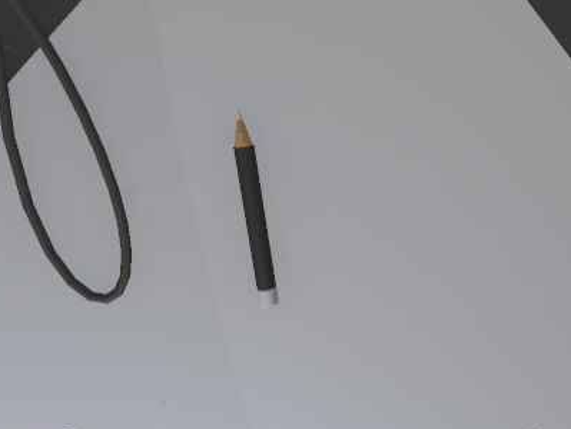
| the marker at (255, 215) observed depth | 0.348 meters |
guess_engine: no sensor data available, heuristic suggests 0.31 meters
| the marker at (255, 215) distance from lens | 0.348 meters |
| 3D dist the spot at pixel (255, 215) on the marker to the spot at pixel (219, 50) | 0.089 meters |
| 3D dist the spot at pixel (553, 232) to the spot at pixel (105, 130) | 0.258 meters |
